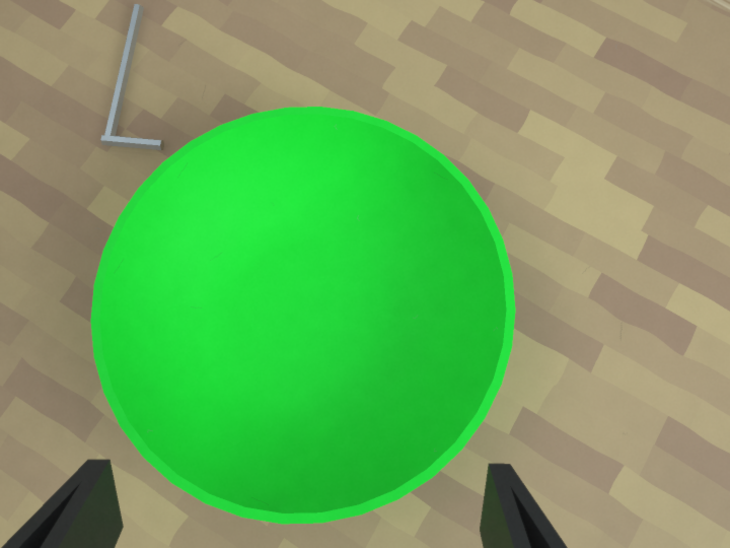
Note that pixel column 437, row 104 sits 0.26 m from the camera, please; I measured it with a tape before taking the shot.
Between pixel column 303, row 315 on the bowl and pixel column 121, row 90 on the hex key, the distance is 0.13 m.
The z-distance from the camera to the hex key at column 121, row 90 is 0.26 m.
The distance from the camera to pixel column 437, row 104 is 0.26 m.
